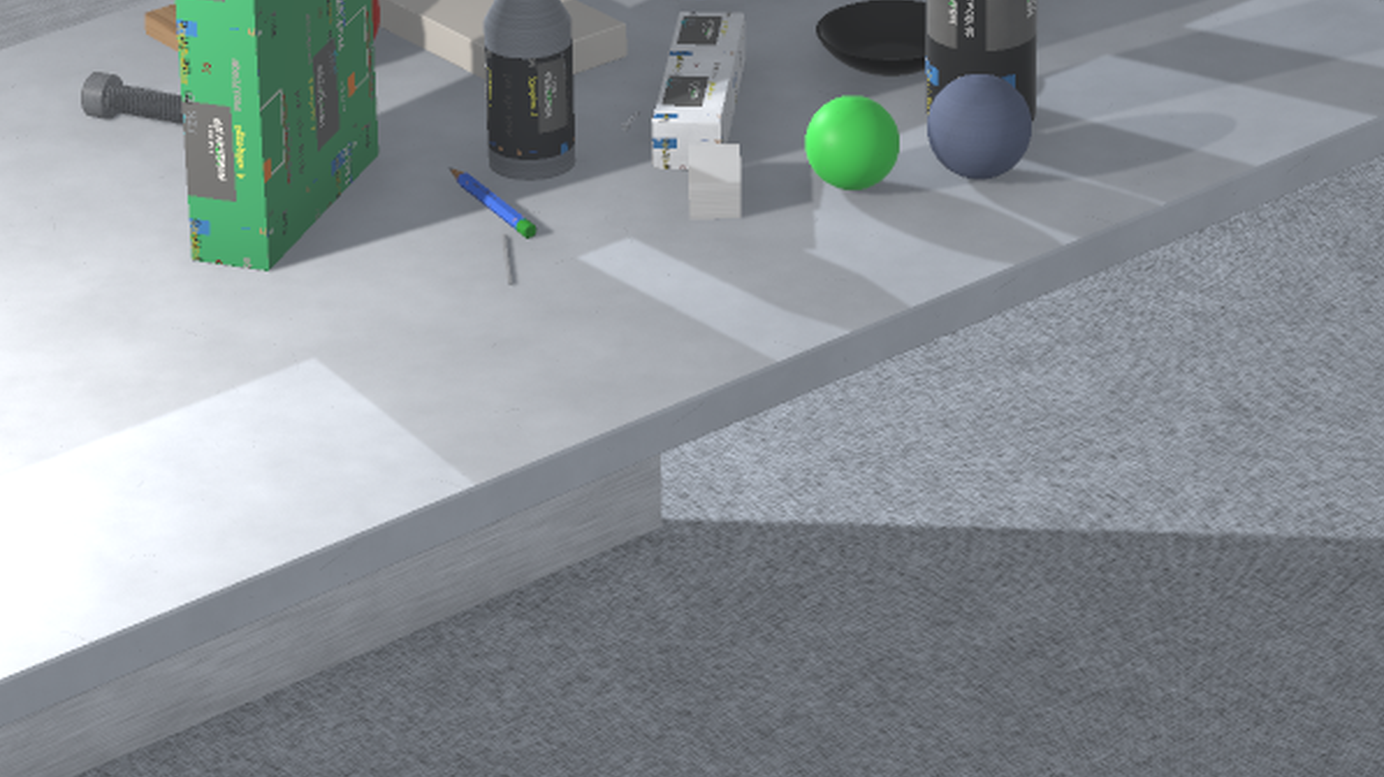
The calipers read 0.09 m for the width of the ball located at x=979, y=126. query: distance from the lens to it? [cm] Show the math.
Physical size ~ 9.0 cm (as stated)
Edge pixels: (928, 126), (1030, 126)
Size in pixels = 1030 - 928 = 102 px
Focal length ~ 5360 px
Distance = focal length * physical size / size in pixels = 5360 * 9.0 / 102 = 472.9 cm
